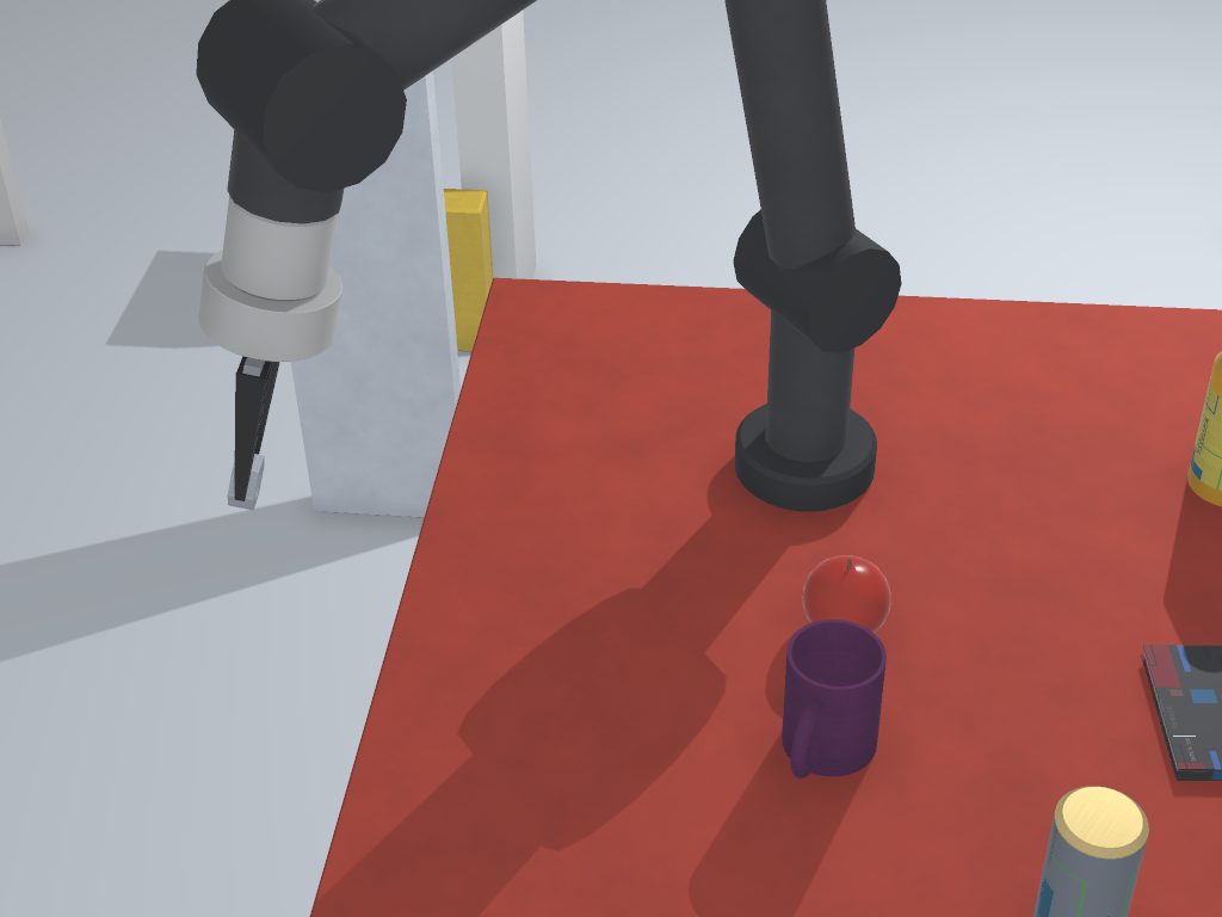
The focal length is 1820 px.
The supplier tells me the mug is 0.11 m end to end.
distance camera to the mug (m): 1.26
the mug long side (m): 0.11
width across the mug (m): 0.07
